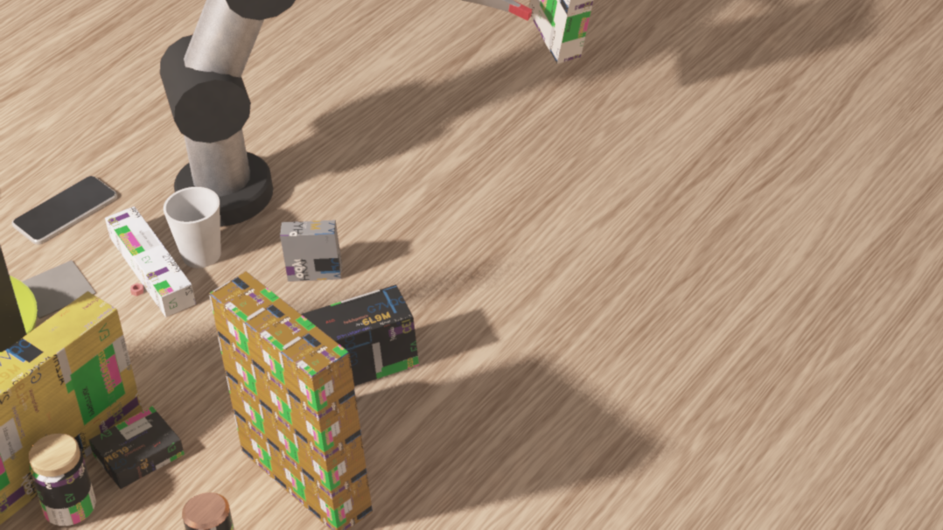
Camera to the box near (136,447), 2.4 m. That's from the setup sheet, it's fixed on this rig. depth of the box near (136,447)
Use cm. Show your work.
Distance from the camera ≈ 240.0 cm (your figure)
There's nothing to calculate: the depth is 240.0 cm.
